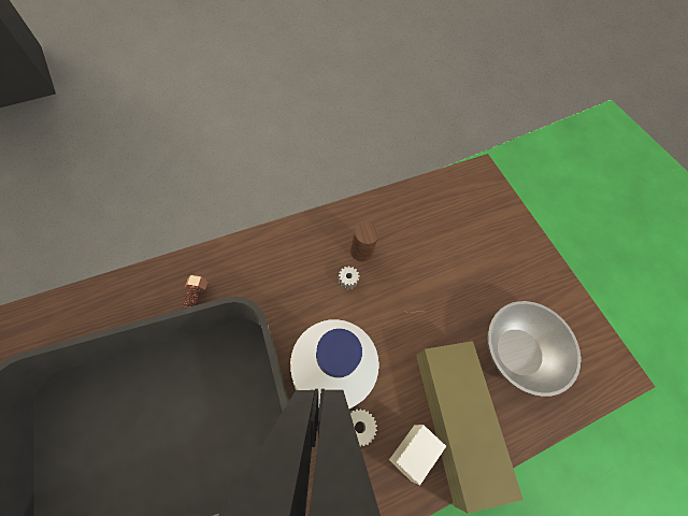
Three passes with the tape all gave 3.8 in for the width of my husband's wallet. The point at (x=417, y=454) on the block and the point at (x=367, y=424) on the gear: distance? around 2 in
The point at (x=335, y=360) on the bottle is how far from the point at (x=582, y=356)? around 12.5 in
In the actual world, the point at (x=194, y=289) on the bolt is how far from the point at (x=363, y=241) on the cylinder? around 7.2 in
